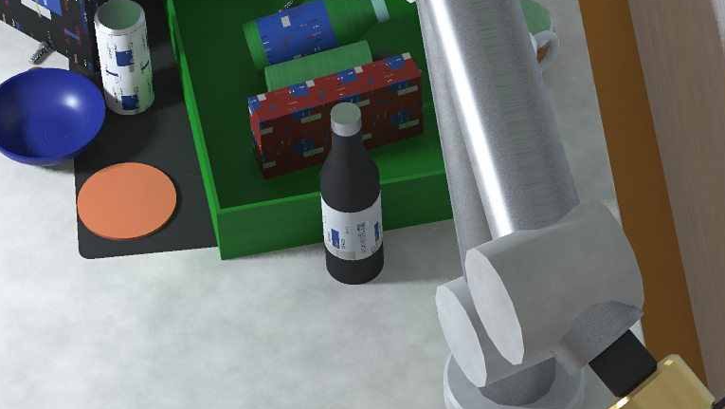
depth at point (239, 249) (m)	3.59
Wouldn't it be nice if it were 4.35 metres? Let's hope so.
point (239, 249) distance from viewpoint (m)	3.59
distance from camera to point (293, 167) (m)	3.66
